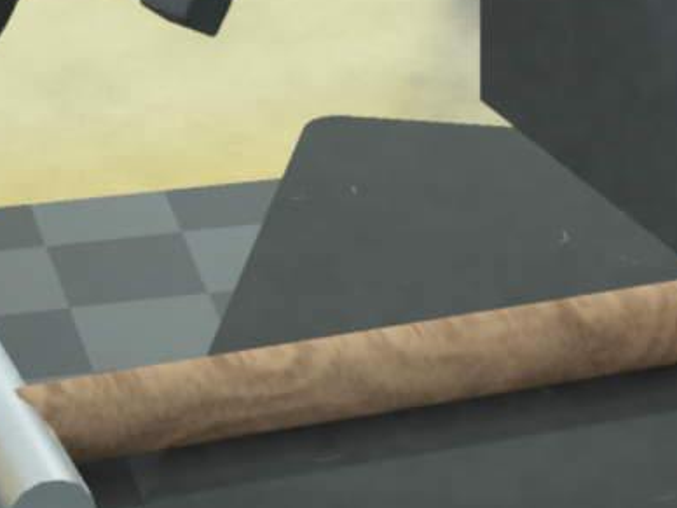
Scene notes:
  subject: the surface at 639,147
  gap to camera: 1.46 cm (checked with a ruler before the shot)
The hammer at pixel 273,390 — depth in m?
1.62 m
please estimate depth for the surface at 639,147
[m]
1.46 cm can't be right. It looks like about 1.46 m.
